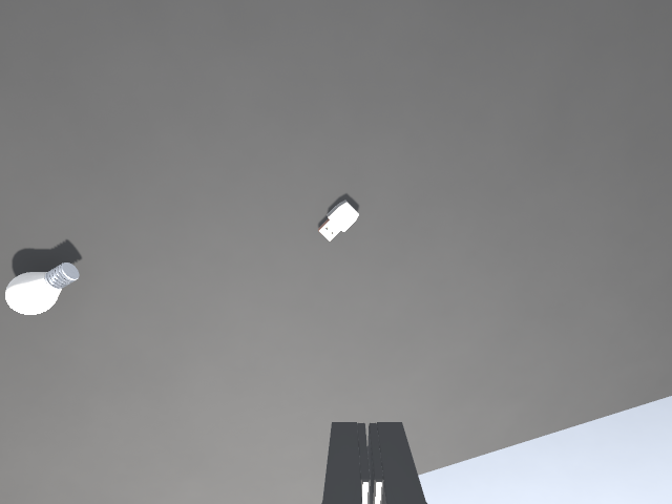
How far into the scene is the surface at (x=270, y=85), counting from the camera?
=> 254 millimetres
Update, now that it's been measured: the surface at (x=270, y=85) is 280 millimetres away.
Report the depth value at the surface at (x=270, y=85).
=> 280 millimetres
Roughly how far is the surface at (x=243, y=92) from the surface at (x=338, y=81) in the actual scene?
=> 68 millimetres
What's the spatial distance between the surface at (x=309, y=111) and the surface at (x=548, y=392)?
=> 385 millimetres
